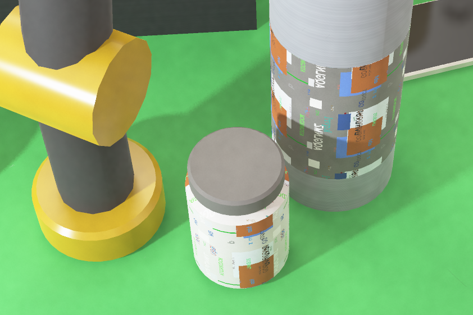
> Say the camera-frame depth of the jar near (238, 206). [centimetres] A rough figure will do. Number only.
68
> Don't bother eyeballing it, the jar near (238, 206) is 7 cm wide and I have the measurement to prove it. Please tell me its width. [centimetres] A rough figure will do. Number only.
7
